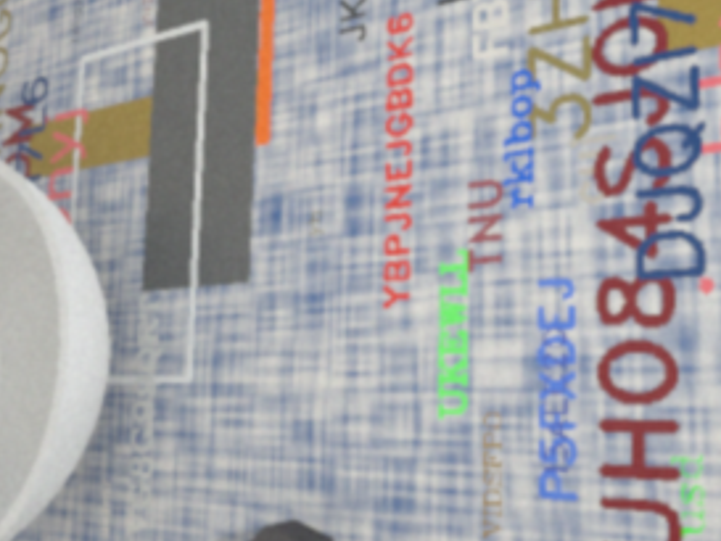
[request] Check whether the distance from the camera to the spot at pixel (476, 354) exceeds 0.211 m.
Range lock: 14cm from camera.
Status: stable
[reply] no
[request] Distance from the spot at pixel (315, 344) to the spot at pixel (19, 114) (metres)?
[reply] roughly 0.117 m
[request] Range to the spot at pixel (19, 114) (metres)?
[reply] roughly 0.228 m
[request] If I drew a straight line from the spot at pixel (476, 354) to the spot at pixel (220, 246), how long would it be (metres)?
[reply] roughly 0.066 m
